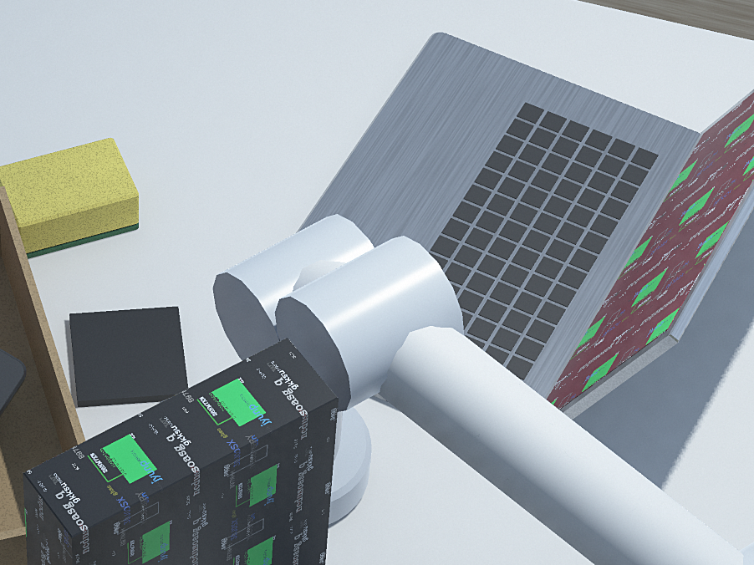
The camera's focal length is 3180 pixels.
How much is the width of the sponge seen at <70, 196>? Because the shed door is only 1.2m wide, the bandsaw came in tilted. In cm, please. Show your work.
Depth ≈ 234.8 cm
Opposite edges: (13, 212), (132, 180)
Span in pixels = sqrt((132 - 13)^2 + (212 - 180)^2) = 123 px
True span = depth * span in pixels / focal length = 234.8 * 123 / 3180 = 9.1 cm
